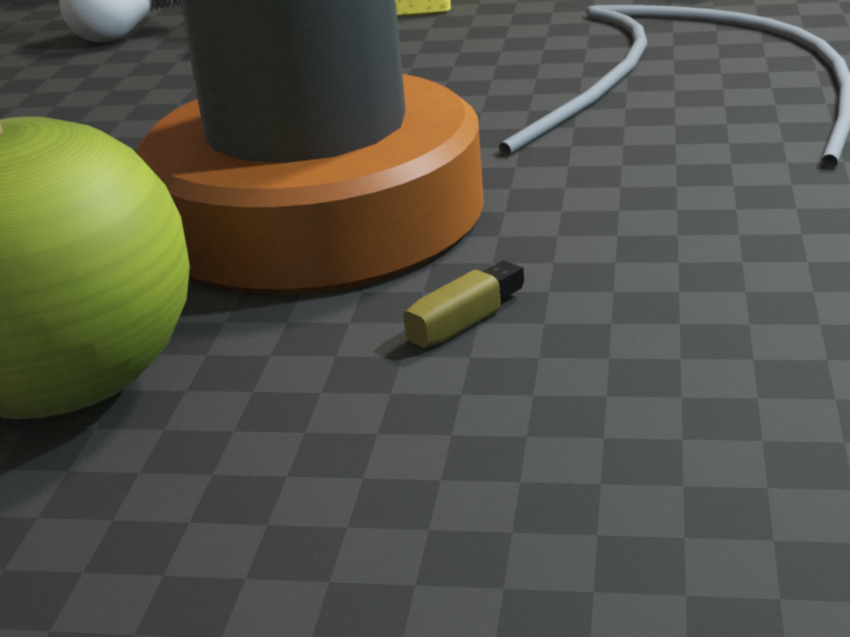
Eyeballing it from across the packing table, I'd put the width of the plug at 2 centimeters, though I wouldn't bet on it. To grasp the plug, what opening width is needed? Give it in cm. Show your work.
Distance from the camera ≈ 37.6 cm
Edges: (453, 281), (476, 323)
Size in the image = √((476 − 453)² + (323 − 281)²) = 48 px
Focal length ≈ 1340 px
True size = distance from the camera × size in the image ÷ focal length = 37.6 × 48 ÷ 1340 = 1.3 cm
